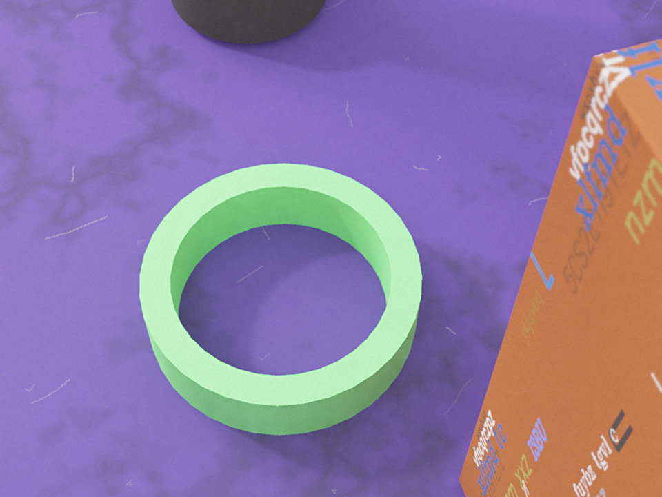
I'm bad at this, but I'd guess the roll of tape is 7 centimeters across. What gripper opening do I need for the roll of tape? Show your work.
Depth ≈ 35.3 cm
Edges: (141, 299), (420, 299)
Size in the image = 420 − 141 = 279 px
Focal length ≈ 1040 px
True size = depth × size in the image ÷ focal length = 35.3 × 279 ÷ 1040 = 9.5 cm
